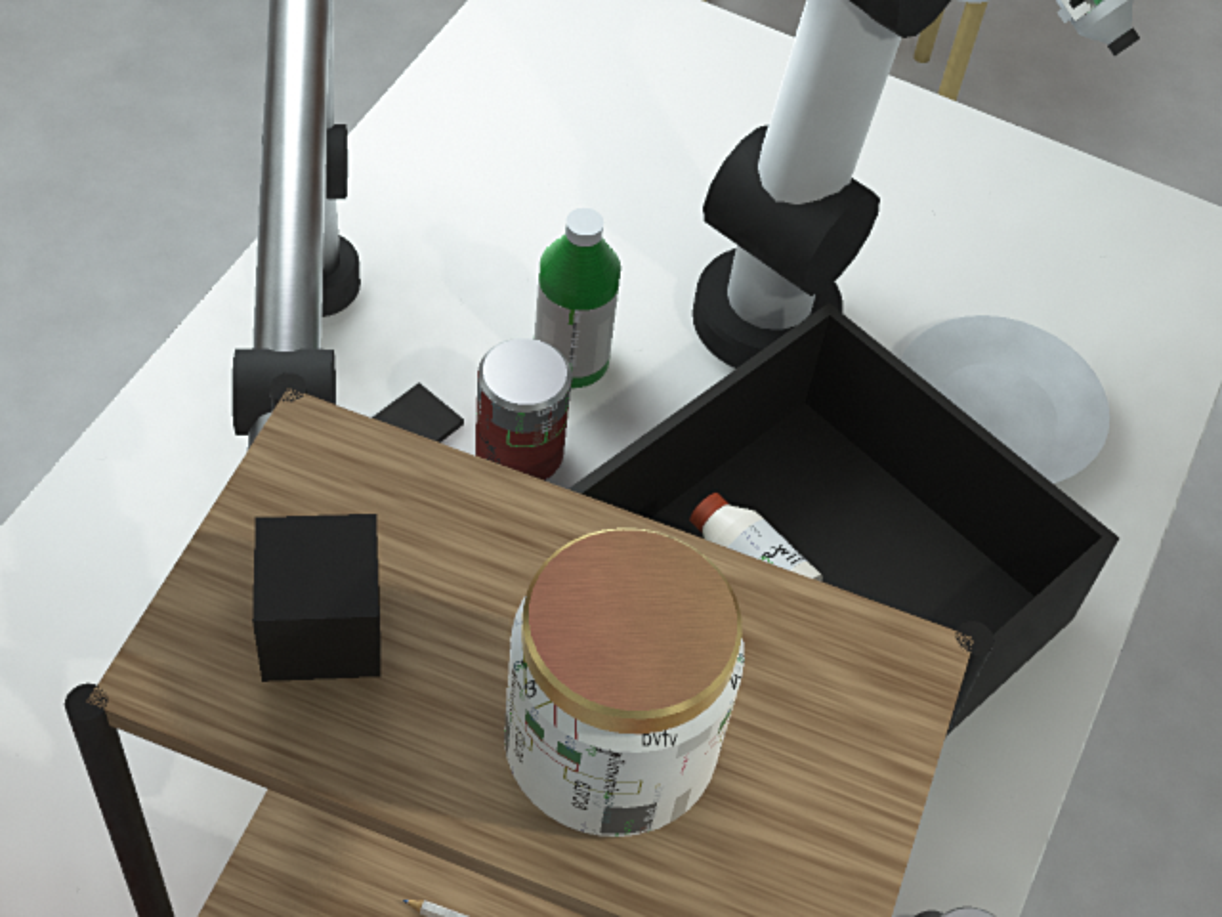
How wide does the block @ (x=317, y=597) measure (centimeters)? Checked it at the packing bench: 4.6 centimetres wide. 4.6 centimeters
